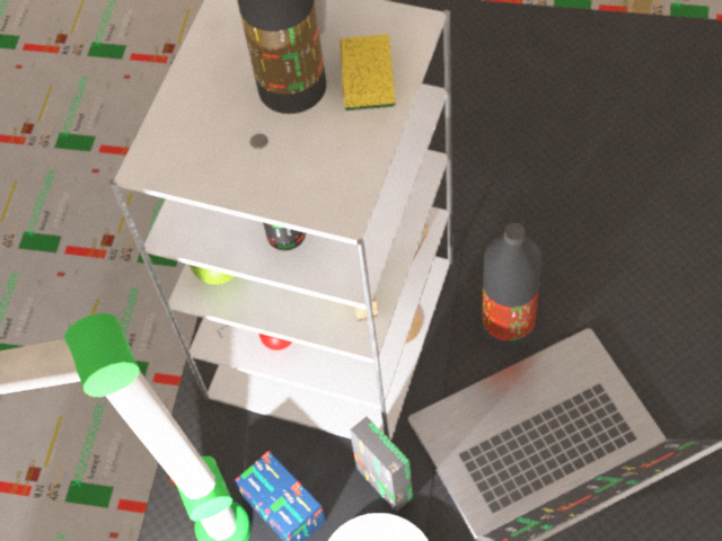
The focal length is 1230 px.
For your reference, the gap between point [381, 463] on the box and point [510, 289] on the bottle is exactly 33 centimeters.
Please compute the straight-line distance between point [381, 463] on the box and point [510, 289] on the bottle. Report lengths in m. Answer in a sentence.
The 3D distance between point [381, 463] on the box and point [510, 289] on the bottle comes to 0.33m.
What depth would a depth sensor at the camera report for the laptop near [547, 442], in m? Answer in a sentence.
In camera coordinates, the laptop near [547, 442] has a depth of 1.95m.
